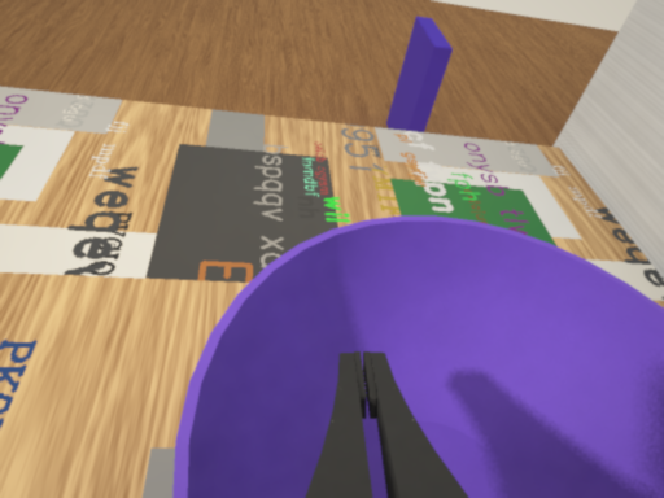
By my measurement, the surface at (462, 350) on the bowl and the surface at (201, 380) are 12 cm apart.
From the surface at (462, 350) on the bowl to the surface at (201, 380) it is 12 cm.
